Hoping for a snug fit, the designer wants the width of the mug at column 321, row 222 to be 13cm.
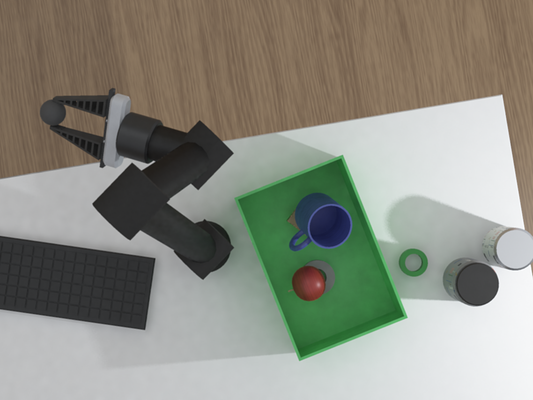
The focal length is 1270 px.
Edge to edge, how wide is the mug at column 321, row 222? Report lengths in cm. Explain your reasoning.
Distance from the camera ~ 219.1 cm
Opposite edges: (295, 222), (351, 222)
Size in pixels = 351 - 295 = 56 px
Physical size = distance from the camera * size in pixels / focal length = 219.1 * 56 / 1270 = 9.7 cm
